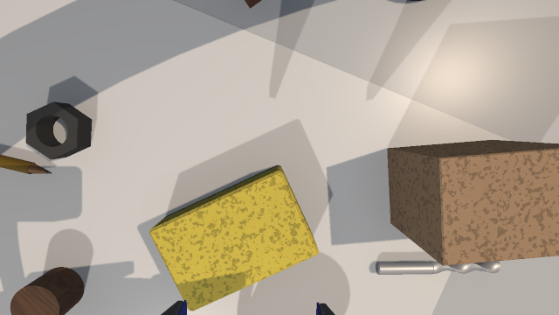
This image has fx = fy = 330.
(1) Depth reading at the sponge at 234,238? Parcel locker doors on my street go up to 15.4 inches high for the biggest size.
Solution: 9.8 inches.
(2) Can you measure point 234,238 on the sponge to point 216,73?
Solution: 5.3 inches.
